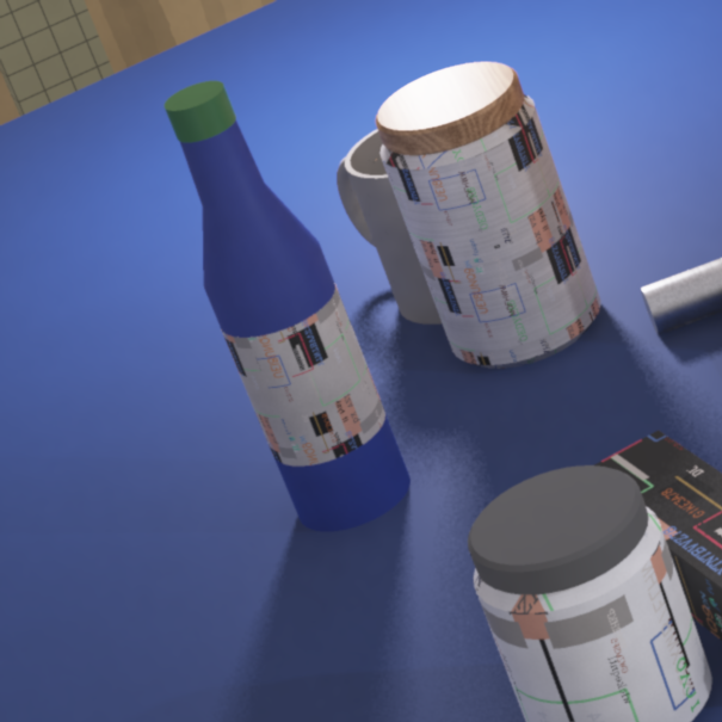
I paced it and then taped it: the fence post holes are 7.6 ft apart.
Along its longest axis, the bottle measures 0.8 ft.
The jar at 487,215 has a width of 0.3 ft.
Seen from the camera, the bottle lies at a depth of 4.4 ft.
